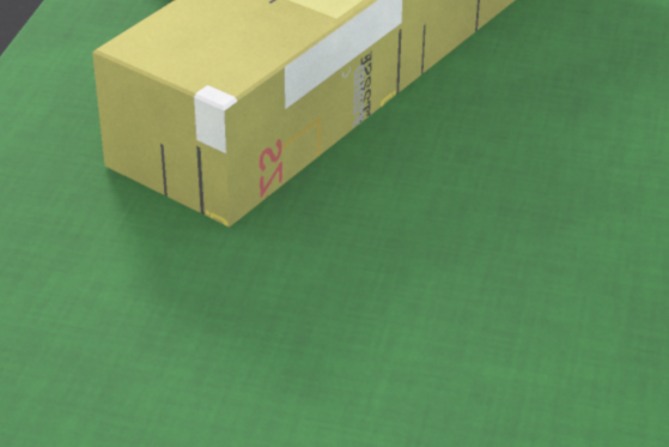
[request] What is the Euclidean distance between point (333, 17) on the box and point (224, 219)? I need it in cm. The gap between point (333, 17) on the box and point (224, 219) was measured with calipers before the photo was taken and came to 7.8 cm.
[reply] 7.8 cm
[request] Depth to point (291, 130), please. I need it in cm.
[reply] 49.9 cm
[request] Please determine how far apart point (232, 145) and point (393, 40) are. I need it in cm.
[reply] 9 cm
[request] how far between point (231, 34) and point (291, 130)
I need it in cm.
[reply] 3.8 cm
